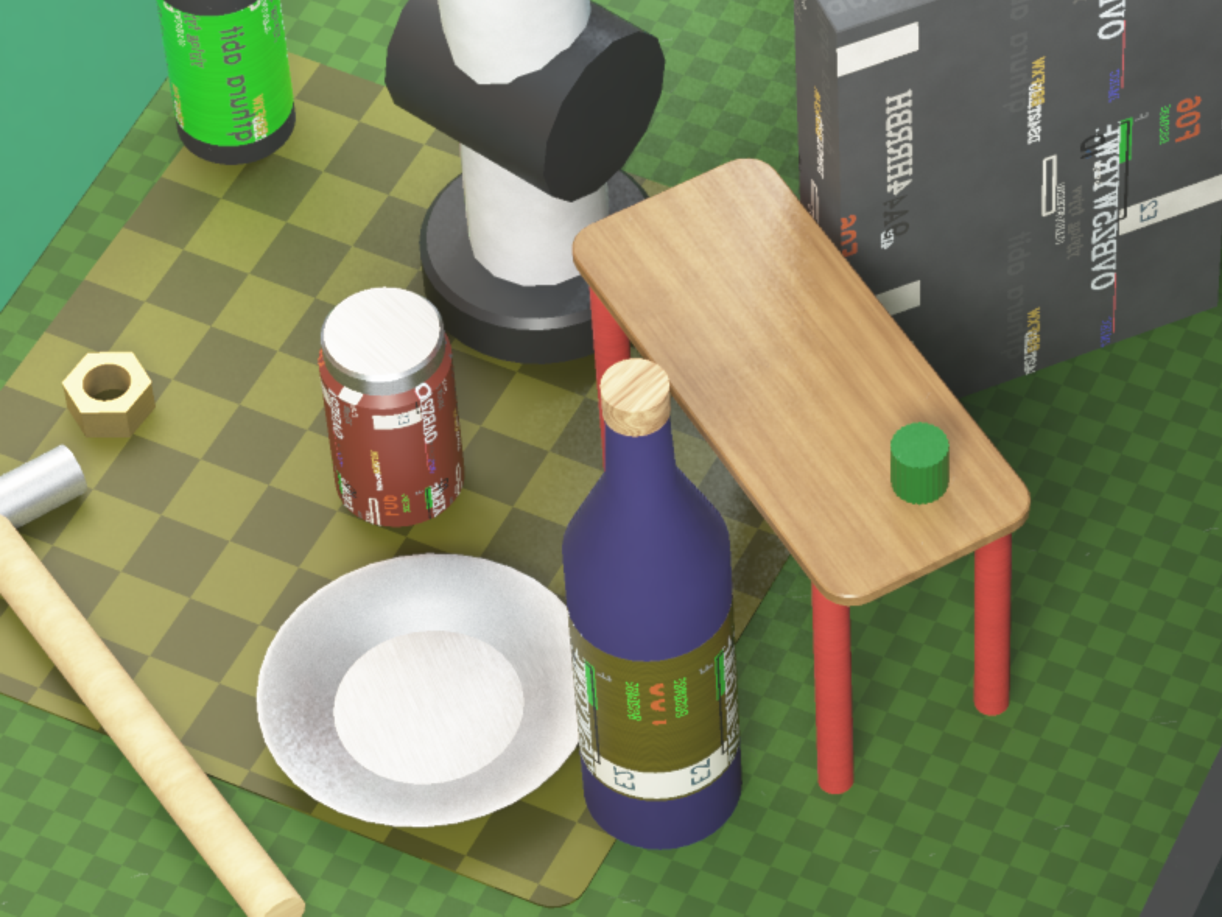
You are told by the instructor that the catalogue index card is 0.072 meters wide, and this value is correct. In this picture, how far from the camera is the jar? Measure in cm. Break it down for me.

Real span: about 6.4 cm
Edges: (325, 414), (457, 399)
Apparent span = sqrt((457 - 325)^2 + (414 - 399)^2) = 133 px
Focal length: about 5420 px
Distance from the camera = focal length * real span / apparent span = 5420 * 6.4 / 133 = 260.8 cm
